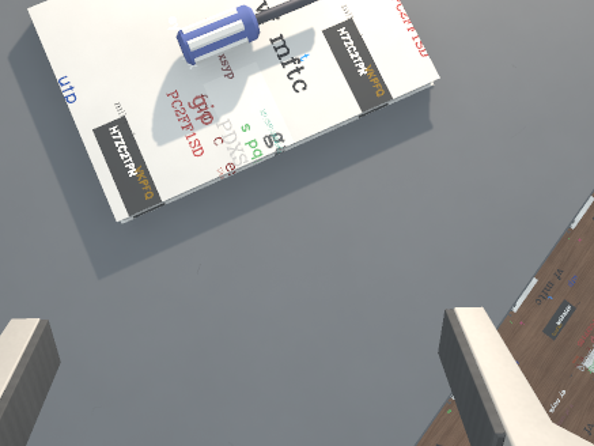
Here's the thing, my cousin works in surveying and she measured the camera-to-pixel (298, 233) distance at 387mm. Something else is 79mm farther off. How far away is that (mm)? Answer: 466
